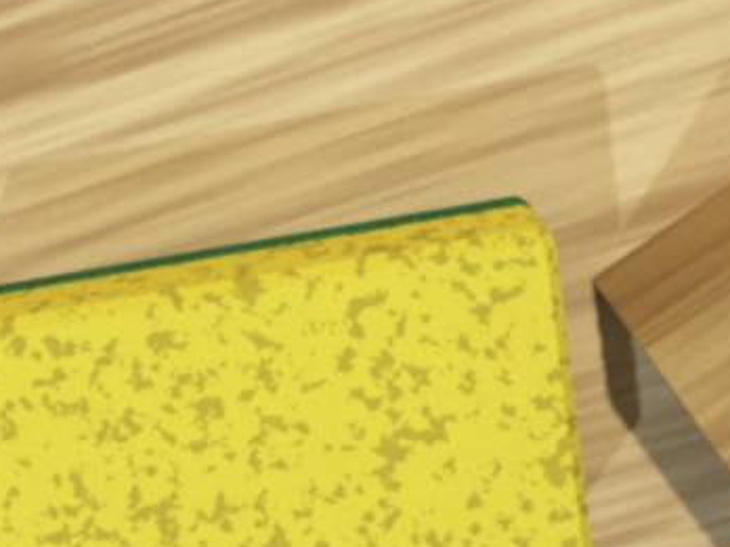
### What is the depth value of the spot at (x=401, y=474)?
22.8 cm.

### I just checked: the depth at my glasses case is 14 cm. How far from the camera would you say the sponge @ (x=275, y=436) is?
About 22.5 cm.

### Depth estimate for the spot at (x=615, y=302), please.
Maybe 23.1 cm.

